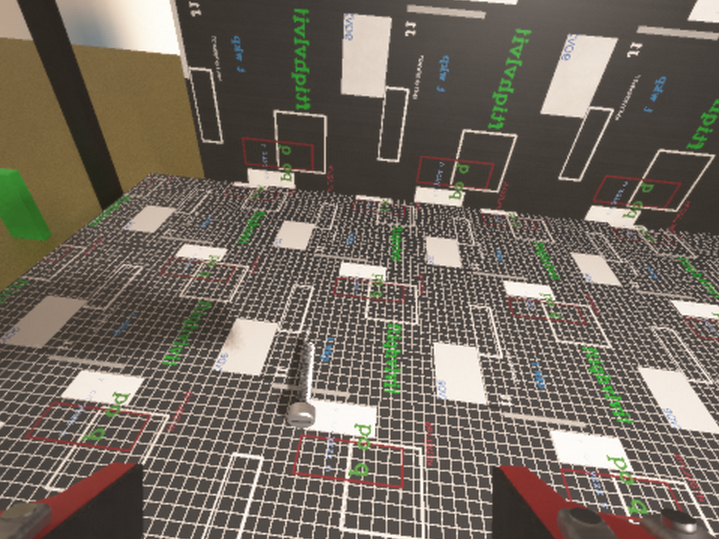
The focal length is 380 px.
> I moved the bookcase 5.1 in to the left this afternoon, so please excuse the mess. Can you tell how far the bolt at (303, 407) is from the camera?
Approx. 9.9 in.
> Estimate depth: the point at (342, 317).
Approx. 13.7 in.
